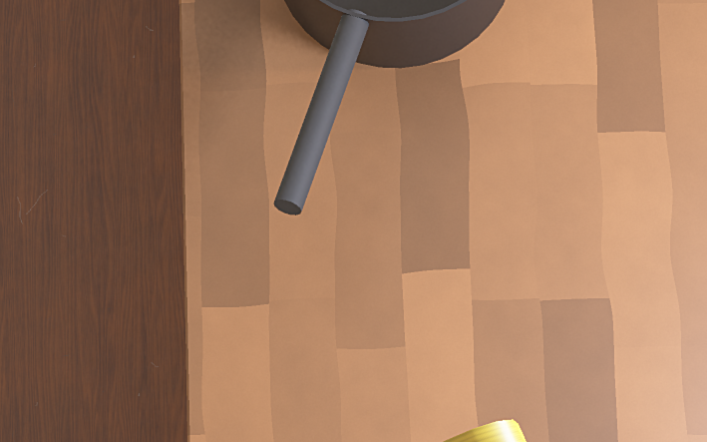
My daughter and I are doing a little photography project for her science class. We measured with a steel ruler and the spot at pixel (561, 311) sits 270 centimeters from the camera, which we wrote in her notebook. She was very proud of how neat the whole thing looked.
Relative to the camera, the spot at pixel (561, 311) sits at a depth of 270 centimeters.
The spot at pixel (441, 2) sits 278 centimeters from the camera.
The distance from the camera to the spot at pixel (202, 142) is 275 centimeters.
